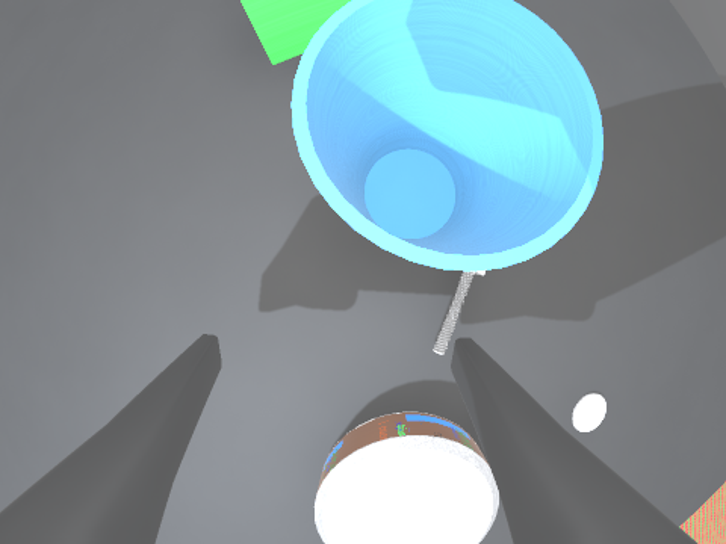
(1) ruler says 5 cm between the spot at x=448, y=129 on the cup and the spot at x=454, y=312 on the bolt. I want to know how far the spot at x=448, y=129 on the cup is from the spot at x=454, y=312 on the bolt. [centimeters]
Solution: 5
